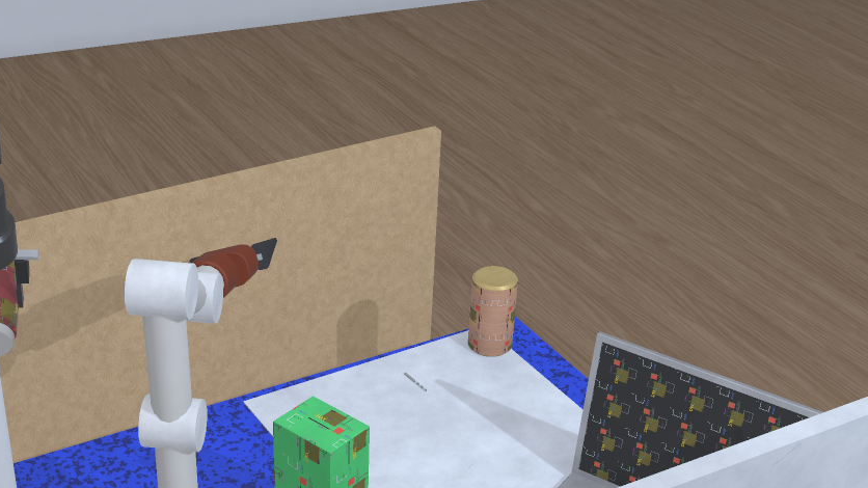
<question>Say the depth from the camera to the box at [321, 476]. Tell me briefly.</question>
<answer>Somewhere near 1.7 meters.</answer>
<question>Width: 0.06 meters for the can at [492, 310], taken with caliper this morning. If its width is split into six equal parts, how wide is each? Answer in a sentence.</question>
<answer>That comes to 0.01 meters.</answer>
